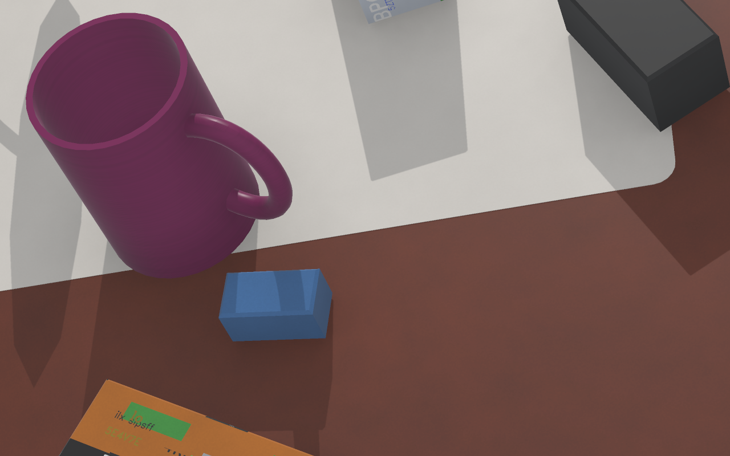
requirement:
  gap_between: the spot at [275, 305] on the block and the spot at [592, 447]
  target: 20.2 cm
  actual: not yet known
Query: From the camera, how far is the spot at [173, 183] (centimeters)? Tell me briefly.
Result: 89.4 centimetres from the camera.
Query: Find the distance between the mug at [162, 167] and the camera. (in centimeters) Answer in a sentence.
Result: The depth is 88.5 centimetres.
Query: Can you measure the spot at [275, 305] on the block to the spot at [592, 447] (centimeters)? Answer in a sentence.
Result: They're about 14.5 centimetres apart.
